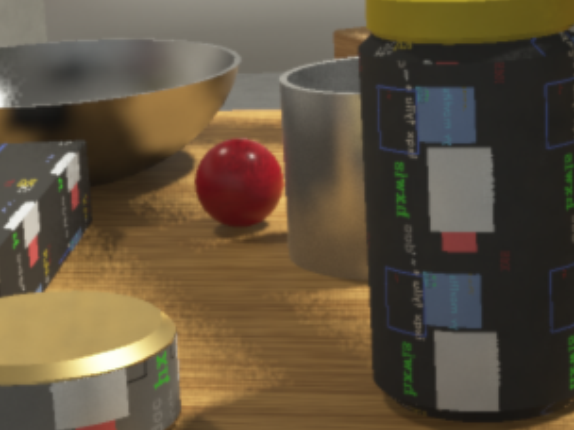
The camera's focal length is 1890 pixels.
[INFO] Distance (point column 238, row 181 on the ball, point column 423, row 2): 0.271 m.
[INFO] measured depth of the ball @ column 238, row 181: 0.826 m.
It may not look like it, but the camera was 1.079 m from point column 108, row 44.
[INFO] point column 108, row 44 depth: 1.079 m.
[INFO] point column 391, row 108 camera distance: 0.594 m.
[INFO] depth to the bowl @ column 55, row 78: 1.078 m.
